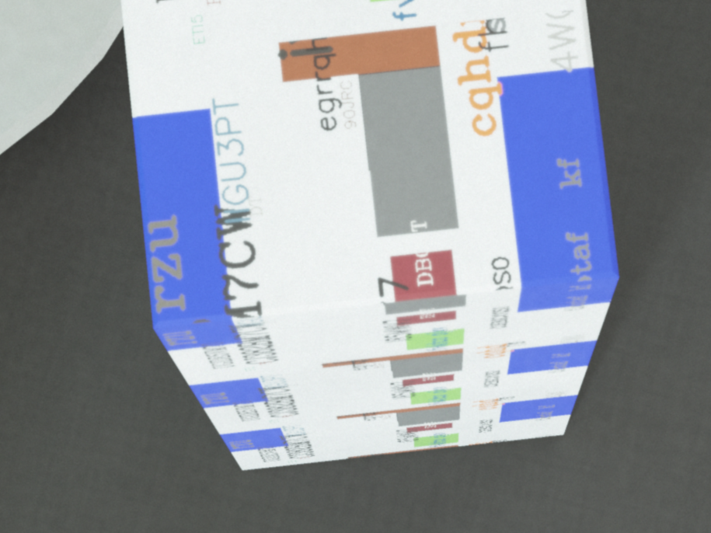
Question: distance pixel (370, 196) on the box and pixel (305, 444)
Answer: That's roughly 18.2 cm.

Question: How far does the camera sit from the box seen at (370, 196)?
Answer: Roughly 47.6 cm.

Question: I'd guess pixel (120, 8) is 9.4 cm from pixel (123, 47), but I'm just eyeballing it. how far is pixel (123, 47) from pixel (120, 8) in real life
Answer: About 2.5 cm apart.

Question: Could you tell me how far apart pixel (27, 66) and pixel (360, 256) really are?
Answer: That's roughly 22.3 cm.

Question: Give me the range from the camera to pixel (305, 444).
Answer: It's roughly 65.2 cm from the lens.

